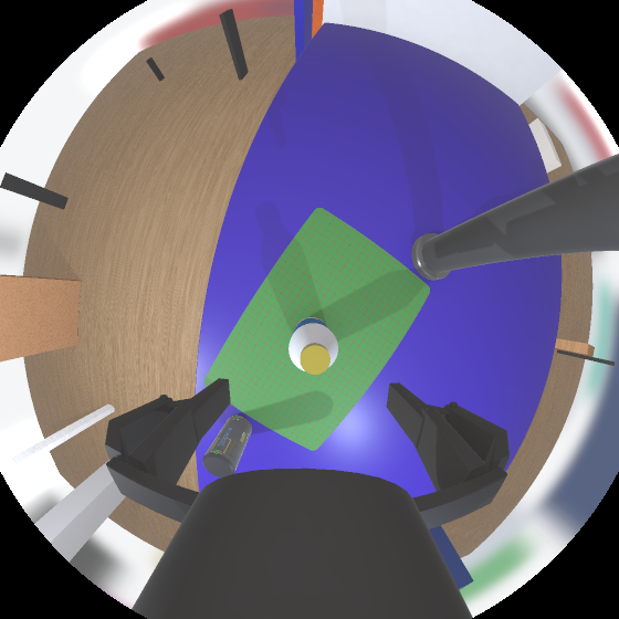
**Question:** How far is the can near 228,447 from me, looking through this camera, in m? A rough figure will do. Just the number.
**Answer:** 0.27

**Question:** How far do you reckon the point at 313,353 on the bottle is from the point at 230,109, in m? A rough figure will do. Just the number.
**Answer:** 2

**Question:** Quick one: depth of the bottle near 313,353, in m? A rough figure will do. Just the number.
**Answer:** 0.21

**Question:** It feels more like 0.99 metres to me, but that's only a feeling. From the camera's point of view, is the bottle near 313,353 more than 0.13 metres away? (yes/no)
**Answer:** yes

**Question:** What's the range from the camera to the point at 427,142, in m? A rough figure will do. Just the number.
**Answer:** 0.36

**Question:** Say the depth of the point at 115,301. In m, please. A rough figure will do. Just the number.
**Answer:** 1.18

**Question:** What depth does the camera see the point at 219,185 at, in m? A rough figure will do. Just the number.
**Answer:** 1.17

